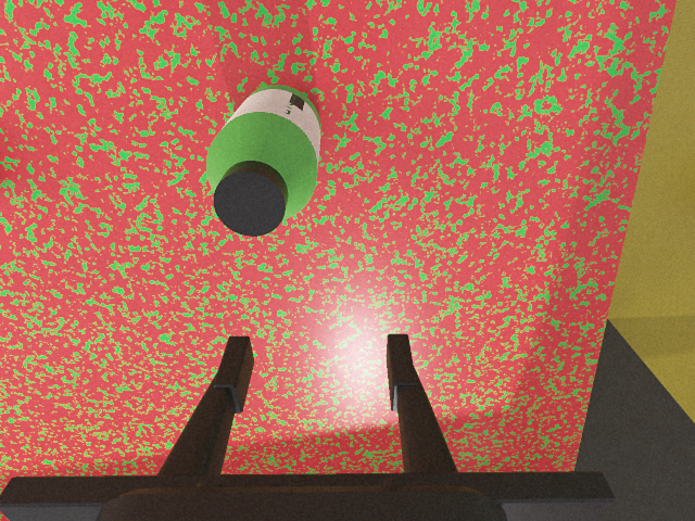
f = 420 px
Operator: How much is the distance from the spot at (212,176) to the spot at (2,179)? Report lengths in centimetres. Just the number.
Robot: 19.7
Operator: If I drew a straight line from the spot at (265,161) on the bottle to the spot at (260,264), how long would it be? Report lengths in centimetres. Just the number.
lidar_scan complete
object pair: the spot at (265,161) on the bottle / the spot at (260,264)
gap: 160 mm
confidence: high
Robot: 16
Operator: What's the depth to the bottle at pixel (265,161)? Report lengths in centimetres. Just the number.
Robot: 18.1
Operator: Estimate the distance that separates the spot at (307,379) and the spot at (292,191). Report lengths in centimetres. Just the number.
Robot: 25.8
